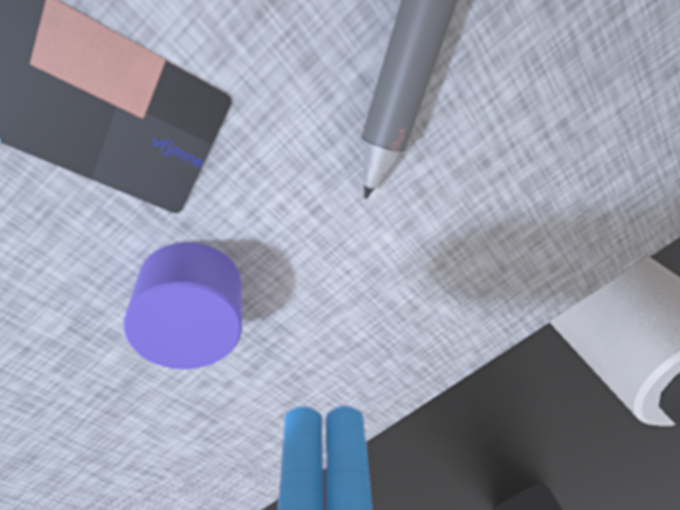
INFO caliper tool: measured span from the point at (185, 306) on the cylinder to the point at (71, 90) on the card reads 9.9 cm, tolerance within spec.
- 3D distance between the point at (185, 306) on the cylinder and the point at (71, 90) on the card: 9.9 cm
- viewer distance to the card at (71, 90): 17.2 cm
